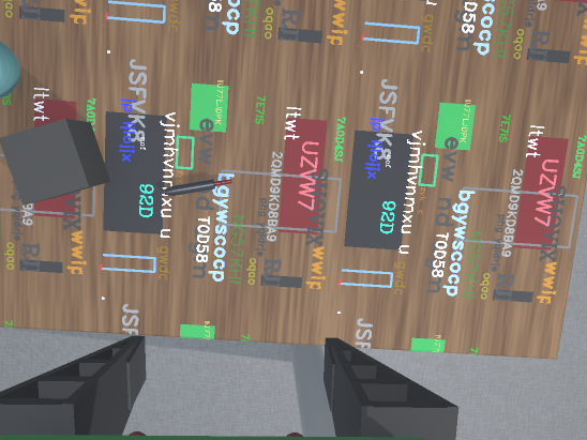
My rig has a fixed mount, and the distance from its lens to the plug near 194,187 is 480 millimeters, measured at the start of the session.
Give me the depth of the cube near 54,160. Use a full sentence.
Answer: The cube near 54,160 has a depth from the camera of 417 millimeters.
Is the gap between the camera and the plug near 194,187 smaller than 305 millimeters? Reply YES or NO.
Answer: NO
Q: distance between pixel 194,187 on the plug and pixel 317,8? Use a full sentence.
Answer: A string stretched from pixel 194,187 on the plug to pixel 317,8 would measure 215 millimeters.
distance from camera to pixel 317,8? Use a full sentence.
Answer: Pixel 317,8 sits 472 millimeters from the camera.
